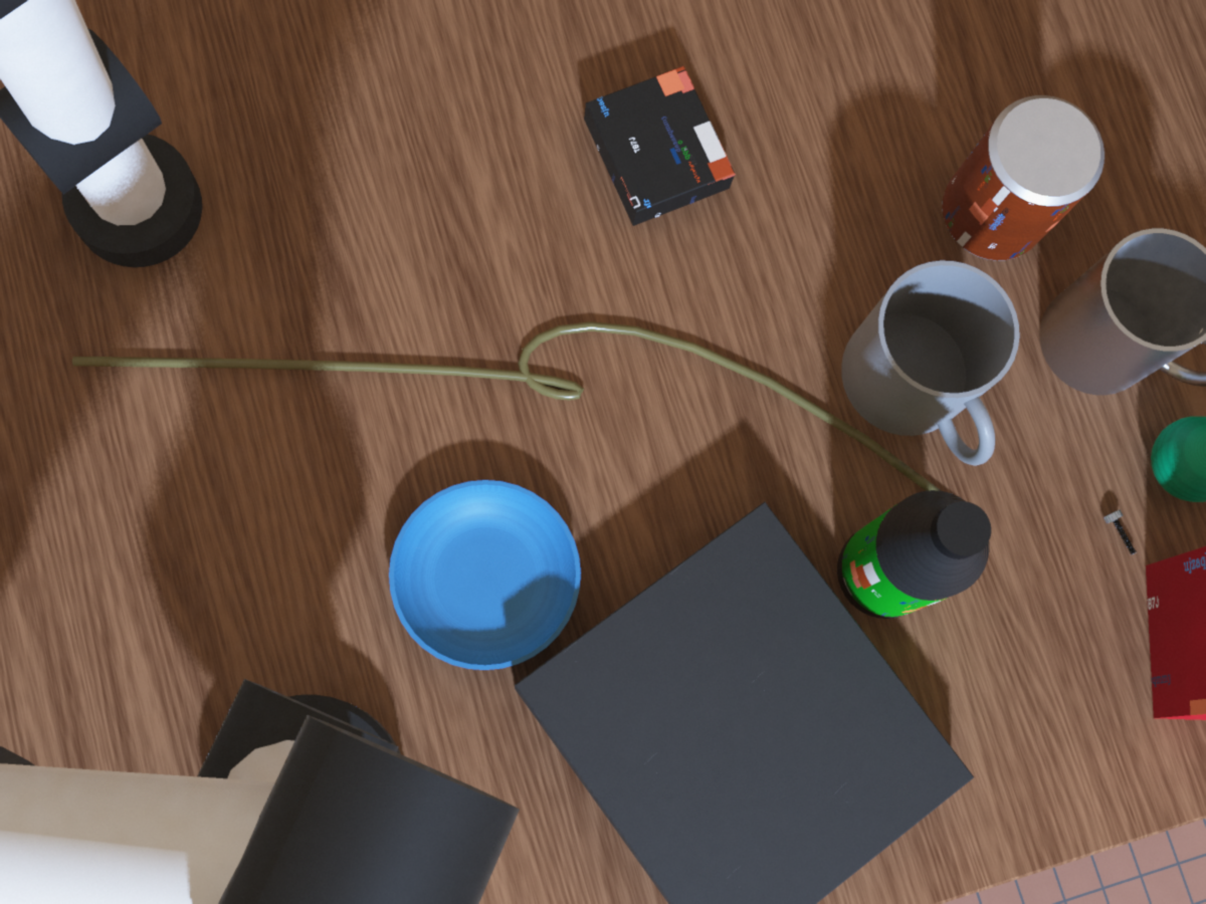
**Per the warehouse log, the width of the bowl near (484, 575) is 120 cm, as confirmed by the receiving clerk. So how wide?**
Roughly 120 millimeters. The 120 cm figure must have the wrong number or unit.

